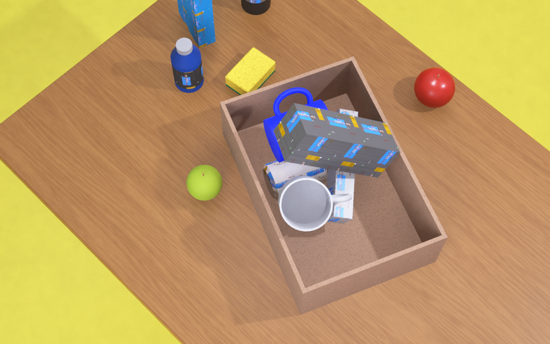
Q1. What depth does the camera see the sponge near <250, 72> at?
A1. 1.72 m

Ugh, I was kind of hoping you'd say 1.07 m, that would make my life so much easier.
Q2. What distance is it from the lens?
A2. 1.72 m

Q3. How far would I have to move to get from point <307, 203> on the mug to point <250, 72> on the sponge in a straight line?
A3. 0.31 m

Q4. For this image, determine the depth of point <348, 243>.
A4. 1.61 m

